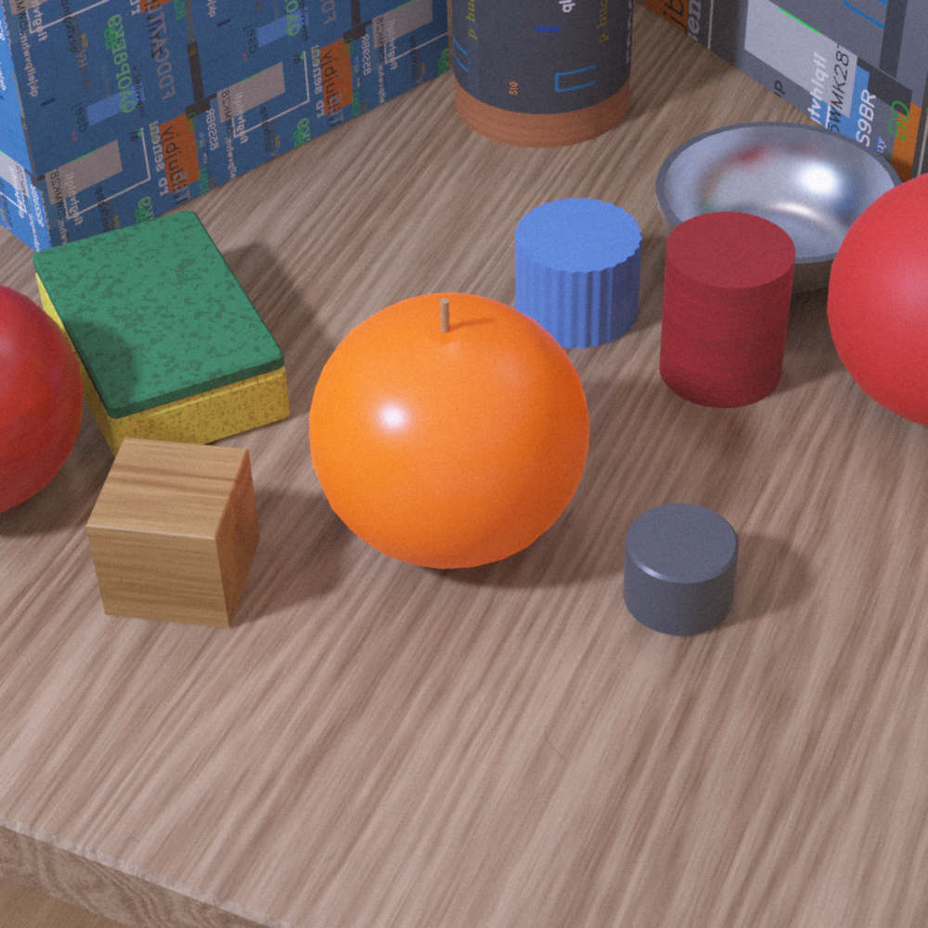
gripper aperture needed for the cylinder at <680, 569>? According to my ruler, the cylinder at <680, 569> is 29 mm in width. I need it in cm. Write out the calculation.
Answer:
Physical size = 2.9 cm (from the question)
There's nothing to calculate: the width is 2.9 cm.
